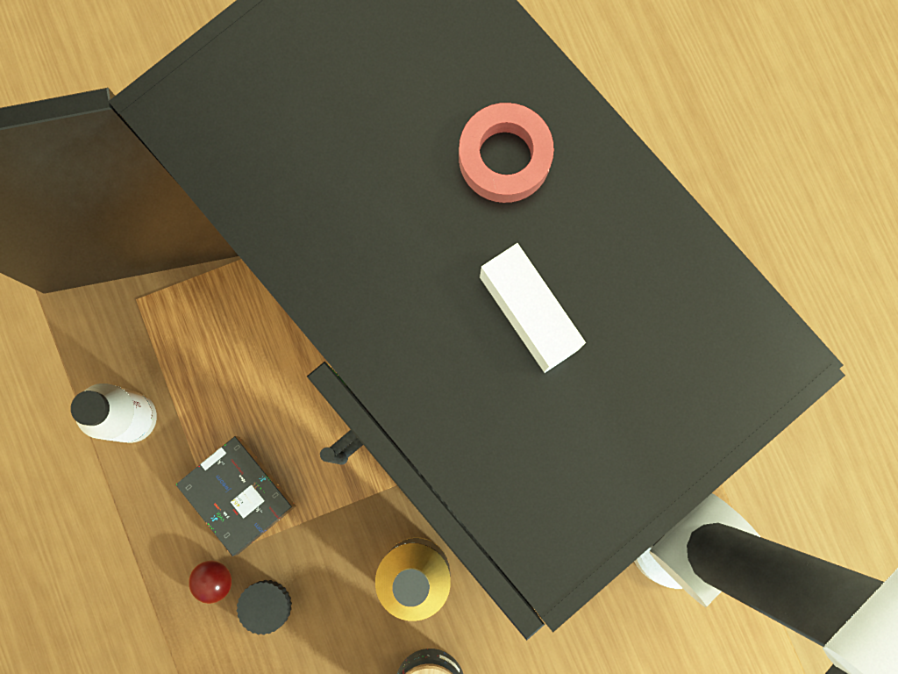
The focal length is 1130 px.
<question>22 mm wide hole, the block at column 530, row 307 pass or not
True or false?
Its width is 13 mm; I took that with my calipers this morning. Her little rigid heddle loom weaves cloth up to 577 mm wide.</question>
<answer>true</answer>
